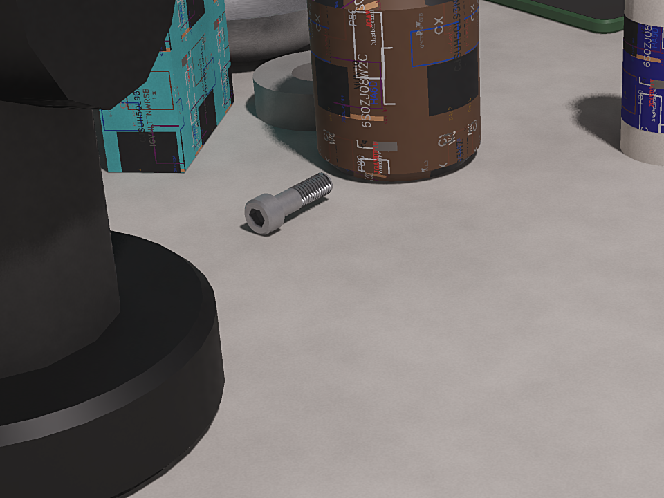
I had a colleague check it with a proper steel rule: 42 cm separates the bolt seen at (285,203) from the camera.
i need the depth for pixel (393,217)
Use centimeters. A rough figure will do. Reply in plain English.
42 cm from the camera.
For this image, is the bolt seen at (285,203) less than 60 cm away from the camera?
yes
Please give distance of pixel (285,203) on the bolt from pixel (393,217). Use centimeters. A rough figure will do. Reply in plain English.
3 cm
